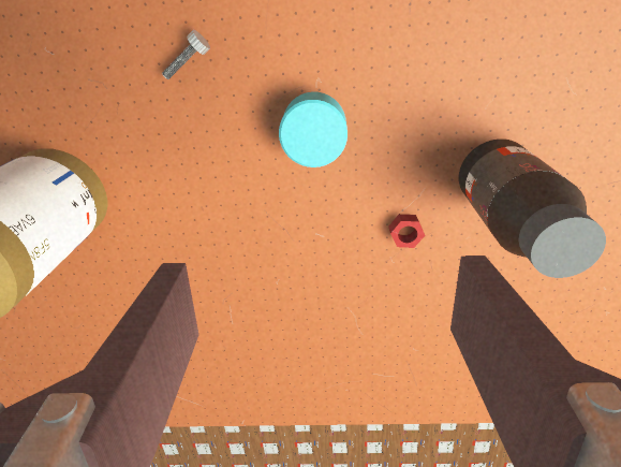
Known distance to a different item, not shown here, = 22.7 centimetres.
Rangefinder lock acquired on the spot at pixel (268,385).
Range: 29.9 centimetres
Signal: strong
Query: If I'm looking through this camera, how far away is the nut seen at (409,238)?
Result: ~23 centimetres
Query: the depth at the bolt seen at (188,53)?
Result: ~18.5 centimetres
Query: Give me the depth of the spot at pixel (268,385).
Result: 29.9 centimetres
